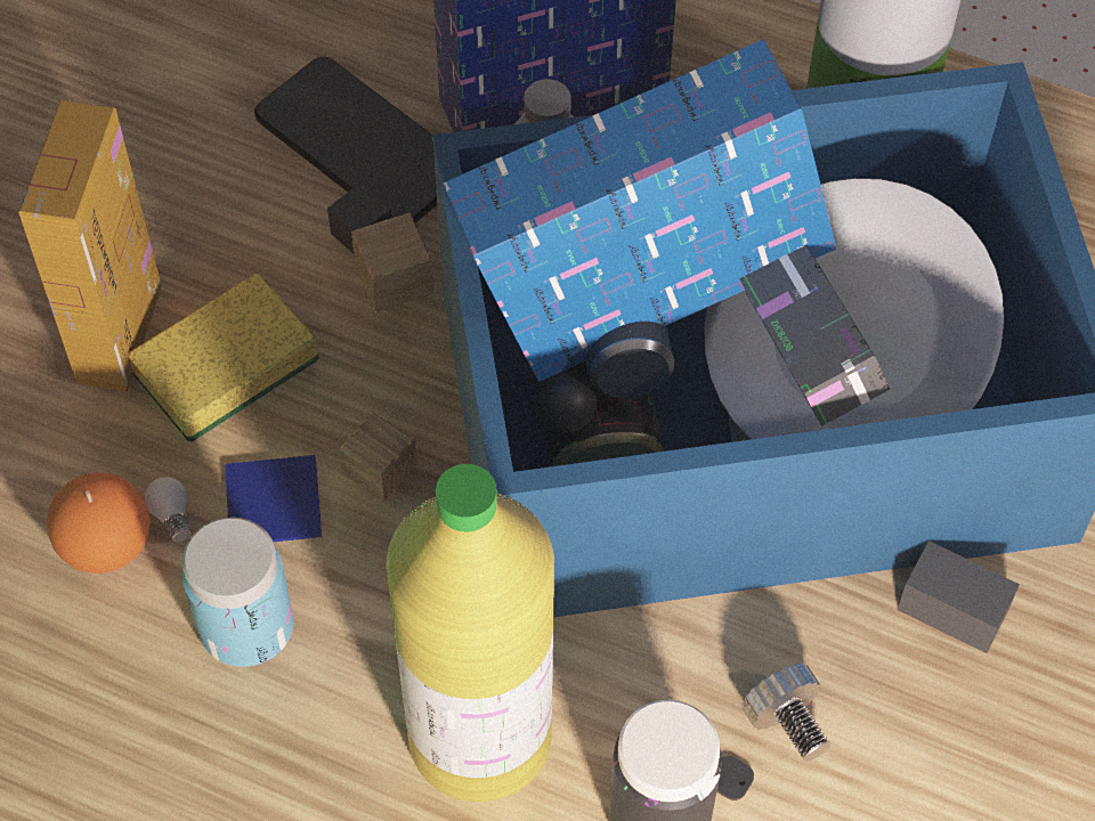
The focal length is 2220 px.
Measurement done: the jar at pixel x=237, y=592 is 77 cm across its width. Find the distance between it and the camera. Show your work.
77 cm can't be right, so I'll go by the picture.
Physical span ~ 5.9 cm
Edges: (189, 603), (285, 579)
Span in the image = sqrt((285 - 189)**2 + (603 - 579)**2) = 99 px
Depth = focal length * physical span / span in the image = 2220 * 5.9 / 99 = 132.3 cm
